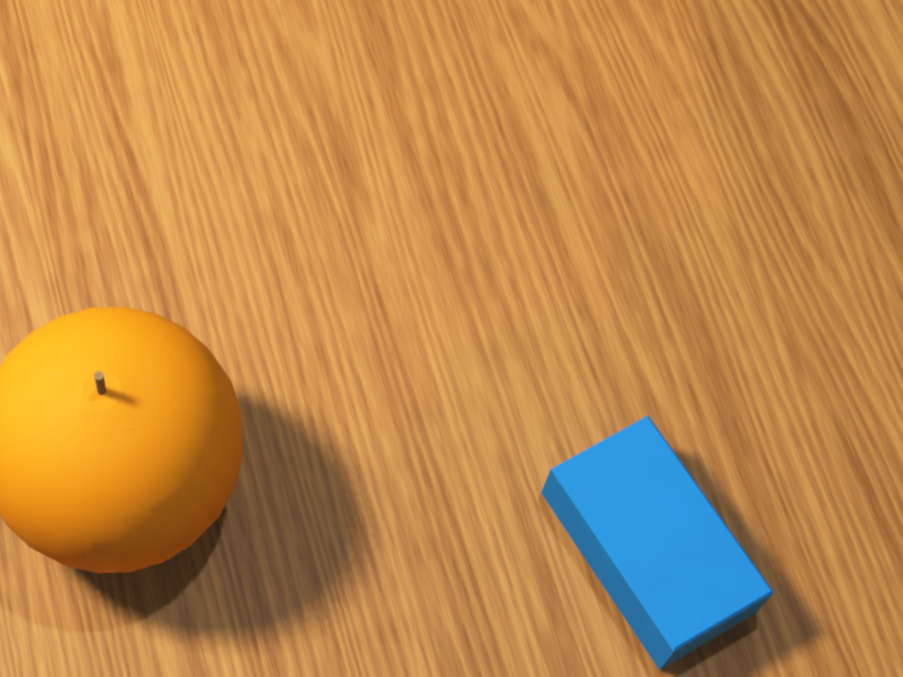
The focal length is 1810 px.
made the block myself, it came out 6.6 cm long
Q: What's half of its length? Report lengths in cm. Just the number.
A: 3.3
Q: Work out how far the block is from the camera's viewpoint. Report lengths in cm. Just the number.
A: 53.9
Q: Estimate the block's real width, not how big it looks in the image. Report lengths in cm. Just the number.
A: 4
